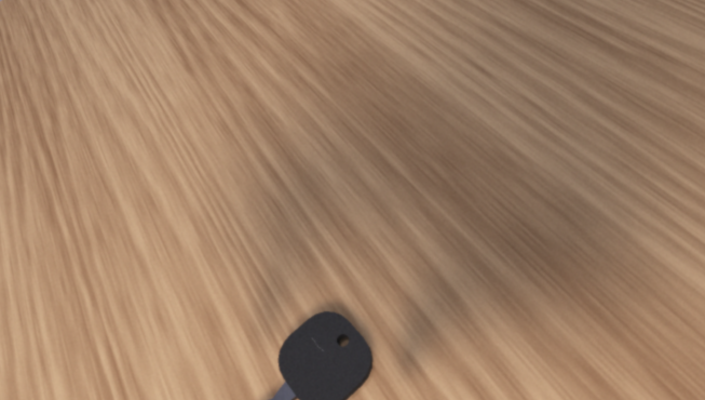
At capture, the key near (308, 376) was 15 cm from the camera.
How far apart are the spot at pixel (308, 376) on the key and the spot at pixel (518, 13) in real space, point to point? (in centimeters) About 17 cm
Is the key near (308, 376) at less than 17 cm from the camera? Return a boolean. True
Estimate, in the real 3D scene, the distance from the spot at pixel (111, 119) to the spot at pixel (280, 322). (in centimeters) About 15 cm
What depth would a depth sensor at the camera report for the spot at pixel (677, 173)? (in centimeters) About 16 cm
